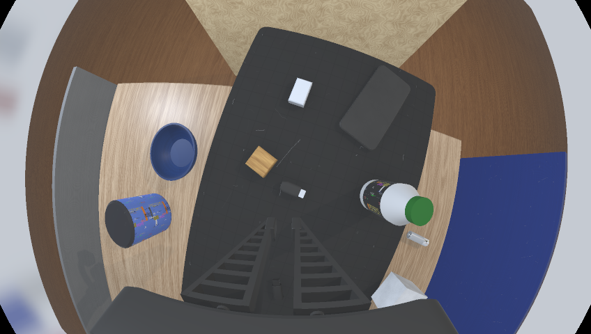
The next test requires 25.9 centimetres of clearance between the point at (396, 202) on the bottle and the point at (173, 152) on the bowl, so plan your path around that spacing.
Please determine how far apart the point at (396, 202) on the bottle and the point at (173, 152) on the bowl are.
35.1 centimetres
